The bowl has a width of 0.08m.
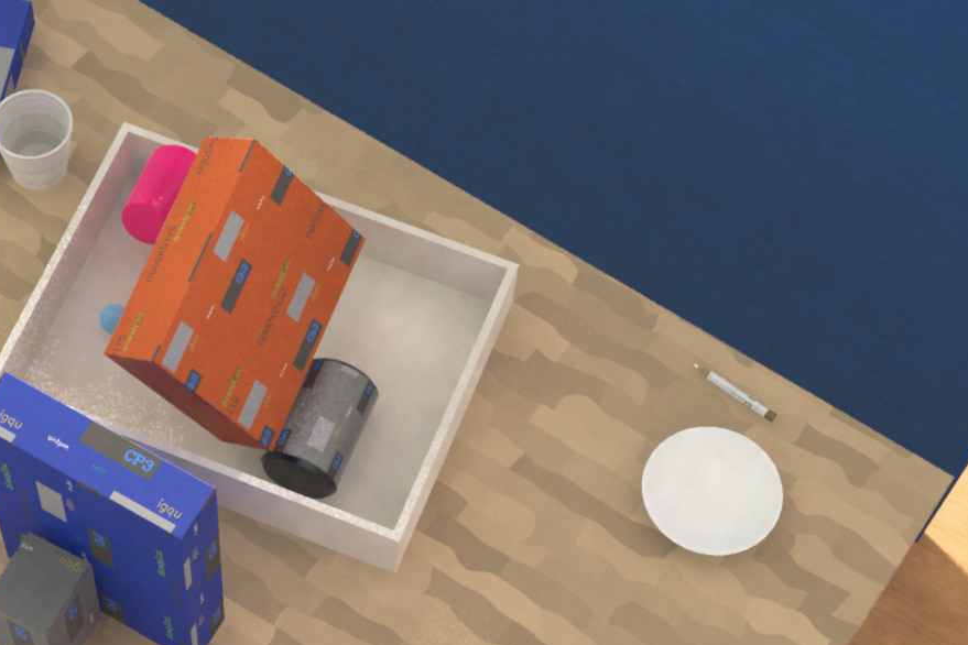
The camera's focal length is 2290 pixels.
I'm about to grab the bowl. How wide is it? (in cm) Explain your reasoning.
Physical size ~ 8.0 cm (as stated)
So the width is 8.0 cm.
